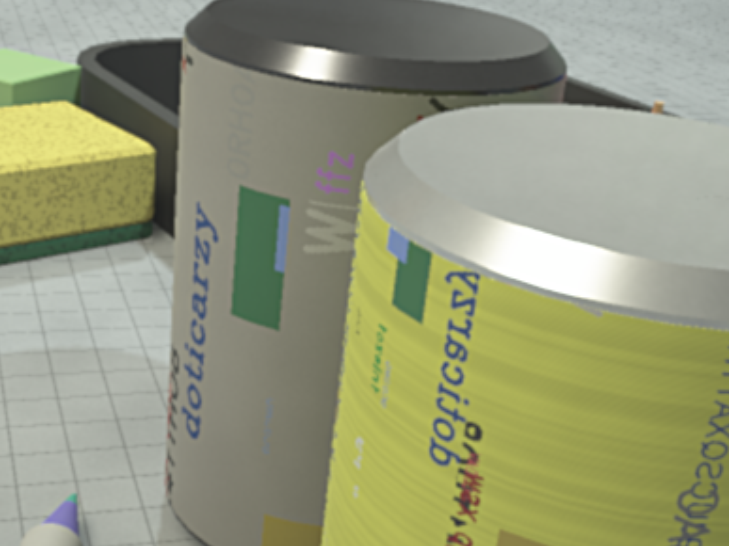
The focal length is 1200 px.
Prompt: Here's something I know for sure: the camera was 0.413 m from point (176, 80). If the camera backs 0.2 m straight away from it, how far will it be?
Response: 0.613 m.

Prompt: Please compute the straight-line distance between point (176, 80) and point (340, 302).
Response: 0.264 m.

